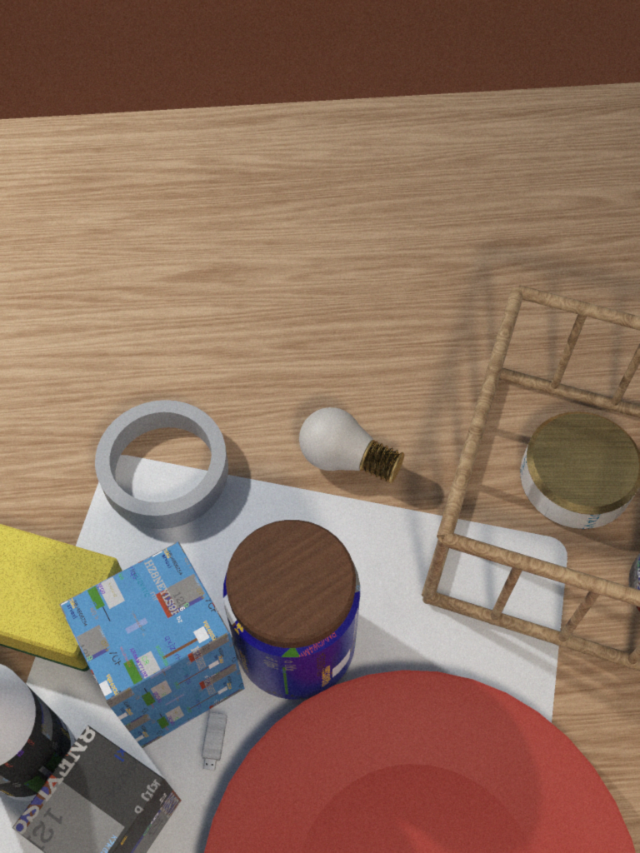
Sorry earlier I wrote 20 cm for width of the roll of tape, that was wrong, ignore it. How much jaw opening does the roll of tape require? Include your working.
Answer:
Depth ≈ 72.7 cm
Edges: (98, 480), (225, 448)
Apparent size = √((225 - 98)² + (480 - 448)²) = 131 px
Focal length ≈ 980 px
True size = depth × apparent size / focal length = 72.7 × 131 / 980 = 9.7 cm
